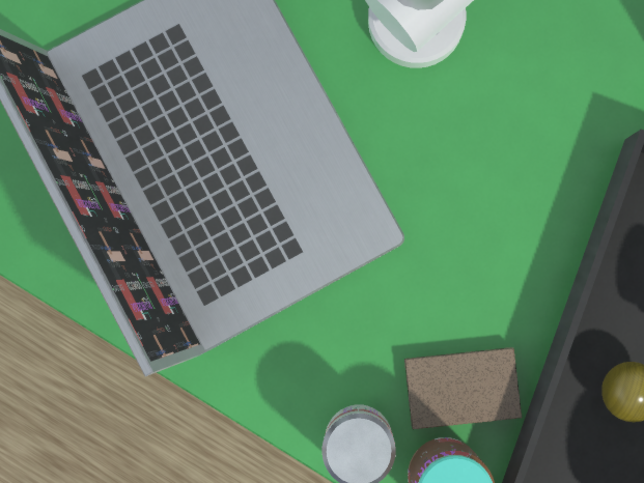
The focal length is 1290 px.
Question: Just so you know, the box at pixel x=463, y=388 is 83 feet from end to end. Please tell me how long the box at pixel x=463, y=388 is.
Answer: About 0.4 feet, going by the photo. Is 83 feet a typo?

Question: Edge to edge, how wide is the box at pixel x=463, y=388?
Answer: The box at pixel x=463, y=388: about 0.2 feet.

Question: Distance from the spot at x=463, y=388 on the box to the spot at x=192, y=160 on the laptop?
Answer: Straight line: 1.1 feet.

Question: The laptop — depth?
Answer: Depth: 4.2 feet.

